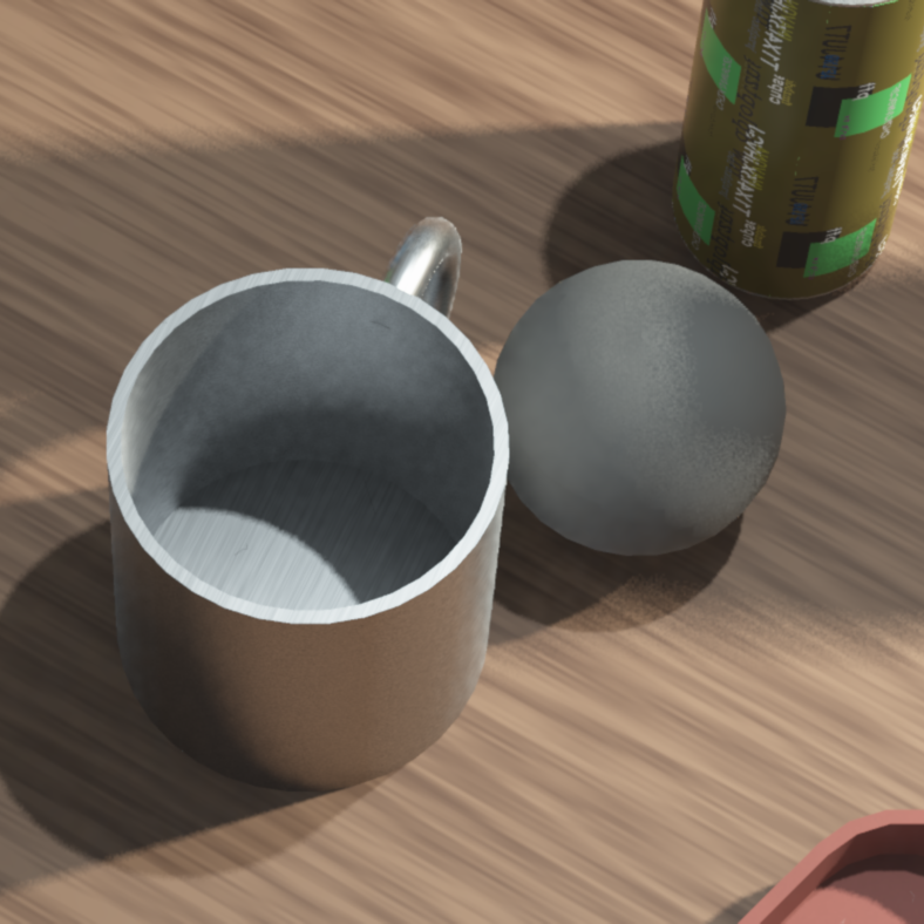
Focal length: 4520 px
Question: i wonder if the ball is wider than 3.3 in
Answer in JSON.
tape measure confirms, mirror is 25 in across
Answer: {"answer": false}

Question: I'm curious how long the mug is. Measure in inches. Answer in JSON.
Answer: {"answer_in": 4.7}

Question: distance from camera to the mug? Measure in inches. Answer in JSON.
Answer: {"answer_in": 40.8}

